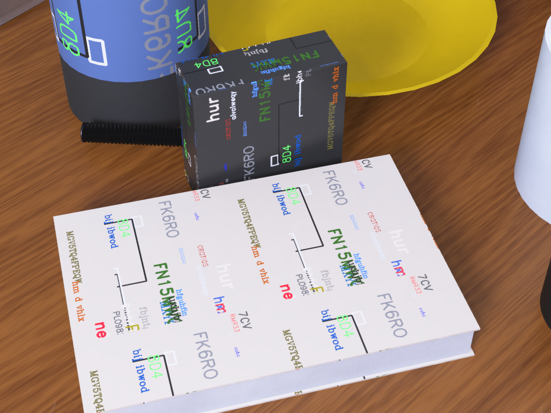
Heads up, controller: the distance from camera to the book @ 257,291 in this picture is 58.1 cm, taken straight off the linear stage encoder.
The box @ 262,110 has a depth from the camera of 62.1 cm.
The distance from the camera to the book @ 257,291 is 58.1 cm.
